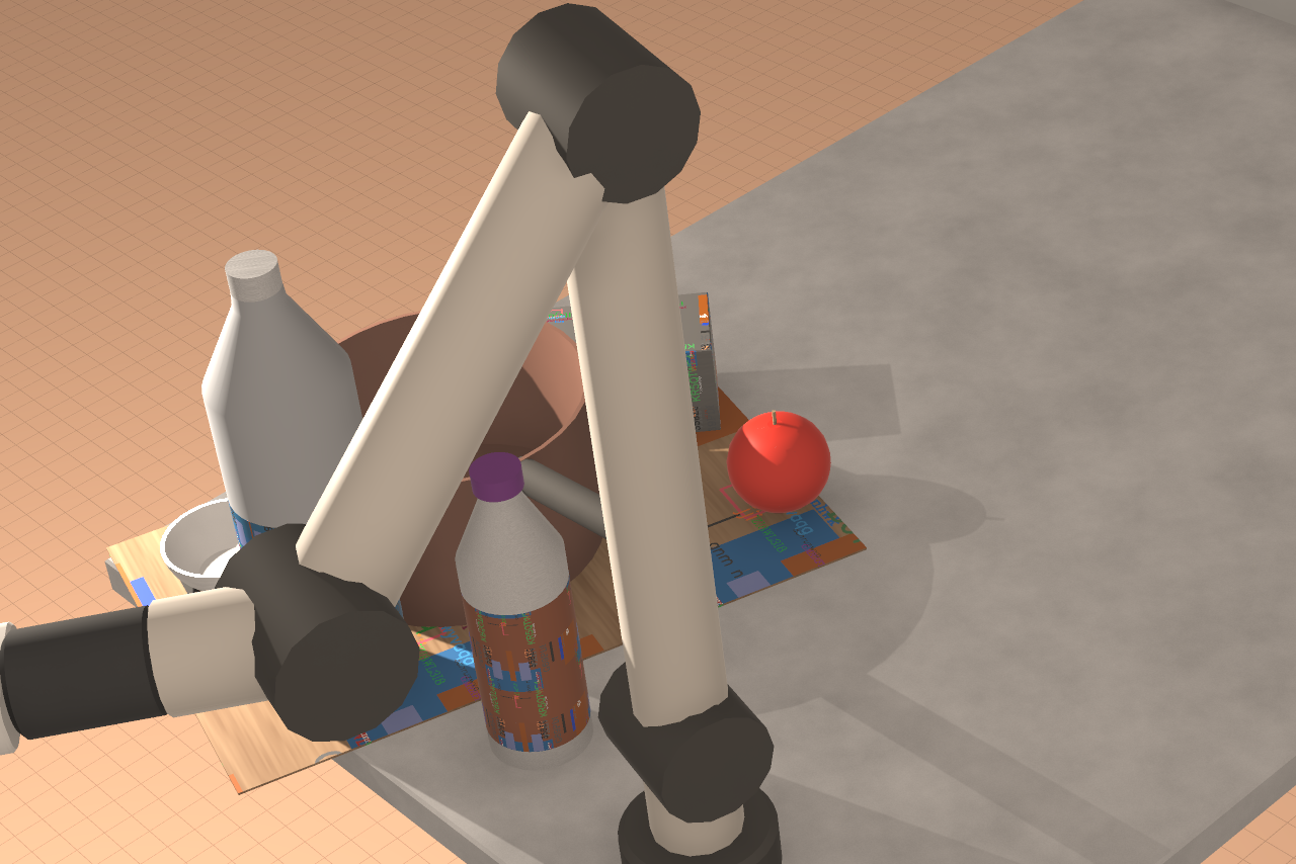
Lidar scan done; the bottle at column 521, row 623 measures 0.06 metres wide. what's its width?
0.06 metres
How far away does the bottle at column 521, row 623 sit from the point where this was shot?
Approx. 1.56 metres
